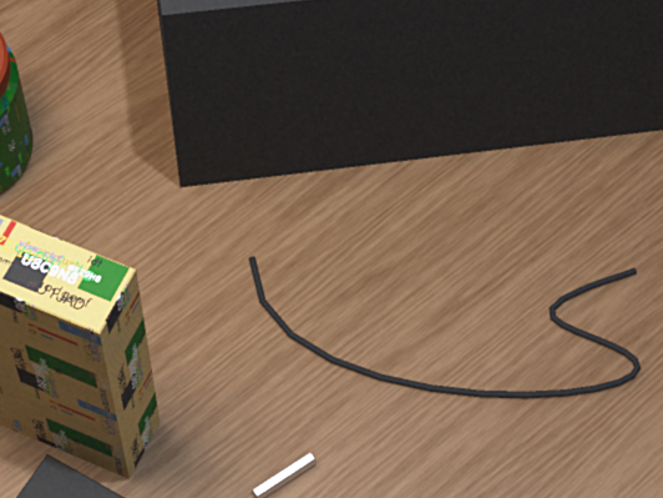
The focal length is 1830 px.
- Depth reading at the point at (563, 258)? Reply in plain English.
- 1.057 m or so.
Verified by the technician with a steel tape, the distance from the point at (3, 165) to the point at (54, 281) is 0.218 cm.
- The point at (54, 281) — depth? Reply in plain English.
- The depth is 0.846 m.
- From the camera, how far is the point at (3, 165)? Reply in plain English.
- Roughly 1.046 m.
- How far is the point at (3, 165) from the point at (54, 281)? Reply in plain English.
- Roughly 0.218 m. The 0.218 cm figure must have the wrong number or unit.
